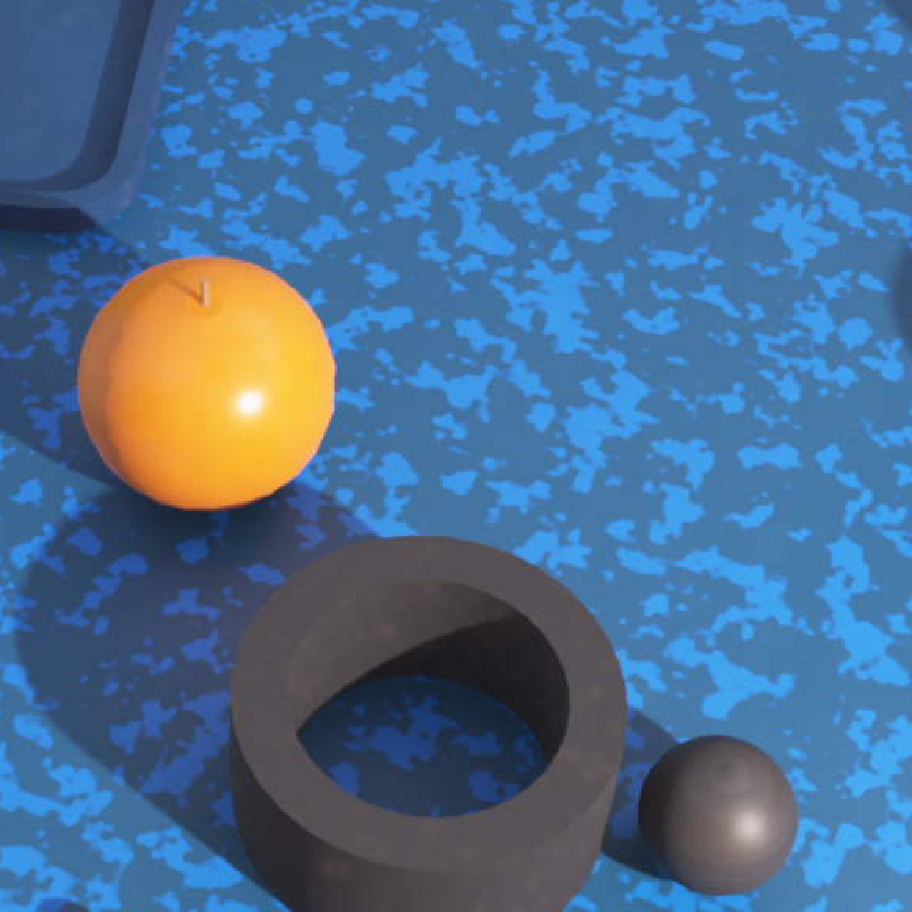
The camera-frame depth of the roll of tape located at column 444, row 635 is 71.5 centimetres.
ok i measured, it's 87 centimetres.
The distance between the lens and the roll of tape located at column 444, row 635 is 87 centimetres.
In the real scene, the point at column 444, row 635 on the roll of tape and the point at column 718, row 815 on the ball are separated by 11.9 centimetres, point to point.
